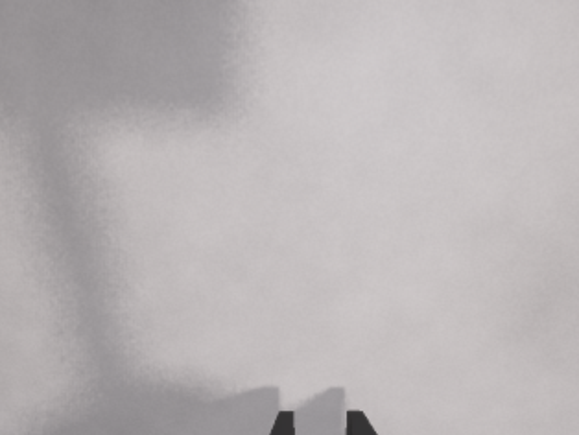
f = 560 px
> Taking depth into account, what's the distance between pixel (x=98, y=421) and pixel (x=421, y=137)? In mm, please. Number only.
127
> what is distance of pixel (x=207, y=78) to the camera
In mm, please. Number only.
134
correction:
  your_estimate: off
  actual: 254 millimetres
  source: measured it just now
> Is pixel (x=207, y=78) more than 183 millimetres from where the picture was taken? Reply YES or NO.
YES
